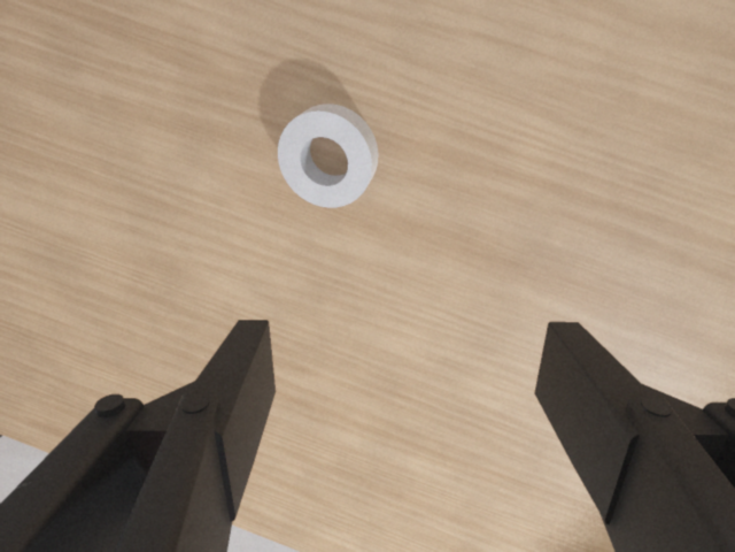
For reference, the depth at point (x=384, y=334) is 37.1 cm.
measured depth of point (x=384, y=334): 37.1 cm.
